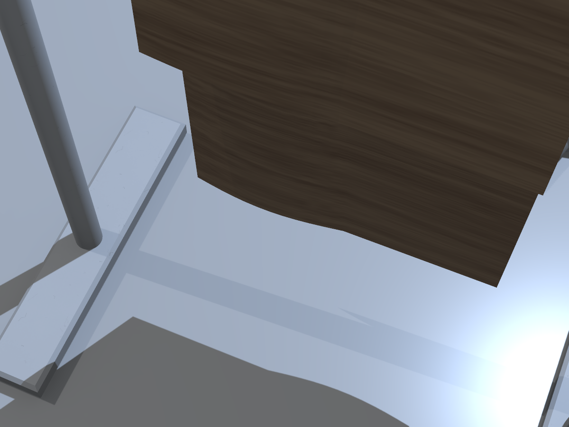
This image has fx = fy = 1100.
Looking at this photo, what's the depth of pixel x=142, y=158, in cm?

56.6 cm

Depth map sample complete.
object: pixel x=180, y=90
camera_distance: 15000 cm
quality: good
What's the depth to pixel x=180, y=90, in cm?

15000 cm can't be right. It looks like about 60 cm.

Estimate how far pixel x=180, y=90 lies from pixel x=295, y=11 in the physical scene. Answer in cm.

30.5 cm

